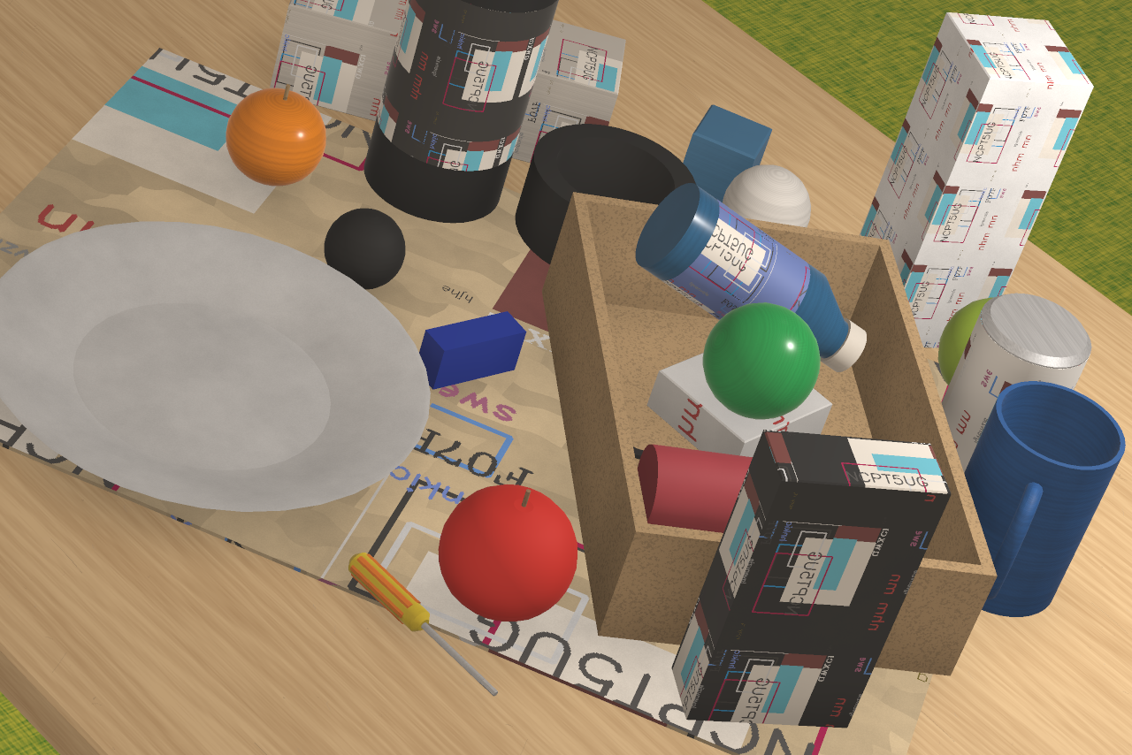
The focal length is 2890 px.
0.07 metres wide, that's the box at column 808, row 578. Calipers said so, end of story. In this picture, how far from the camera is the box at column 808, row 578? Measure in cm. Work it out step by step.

Actual size = 7.0 cm (from the question)
Edges: (718, 546), (897, 616)
Size in pixels = √((897 − 718)² + (616 − 546)²) = 192 px
Distance = focal length × actual size / size in pixels = 2890 × 7.0 / 192 = 105.4 cm
